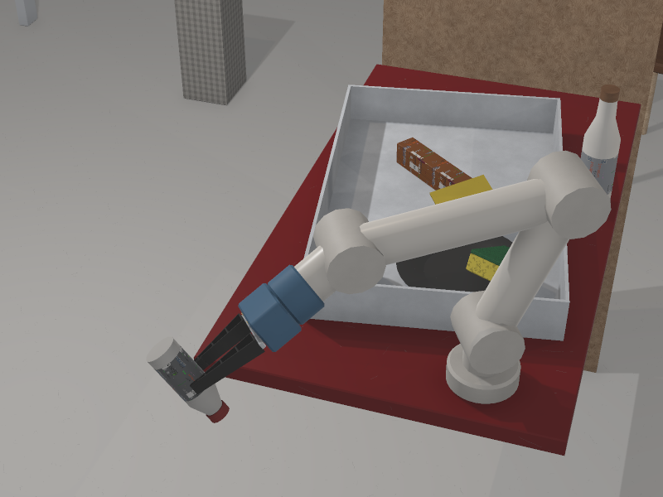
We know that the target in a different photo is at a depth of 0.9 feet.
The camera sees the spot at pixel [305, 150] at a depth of 11.9 feet.
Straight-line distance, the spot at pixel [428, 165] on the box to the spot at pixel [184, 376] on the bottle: 2.3 feet.
